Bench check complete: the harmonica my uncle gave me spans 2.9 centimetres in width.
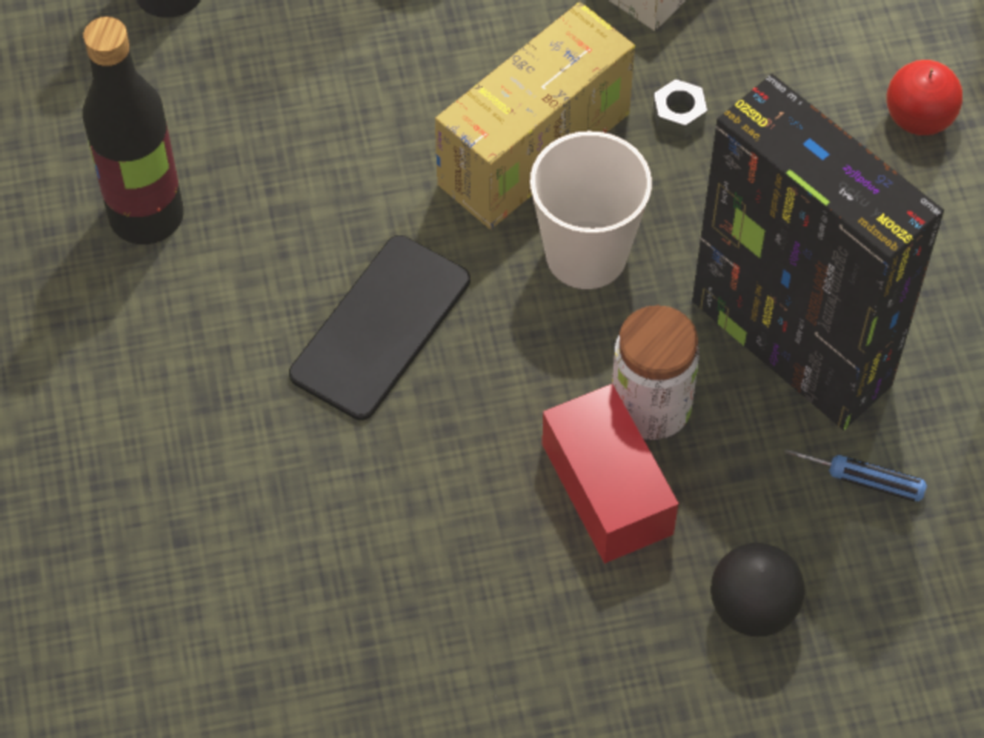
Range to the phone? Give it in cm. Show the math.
True size ≈ 7.5 cm
Edges: (343, 299), (417, 354)
Apparent size = √((417 - 343)² + (354 - 299)²) = 92 px
Focal length ≈ 2420 px
Depth = focal length · true size / apparent size = 2420 · 7.5 / 92 = 197.3 cm
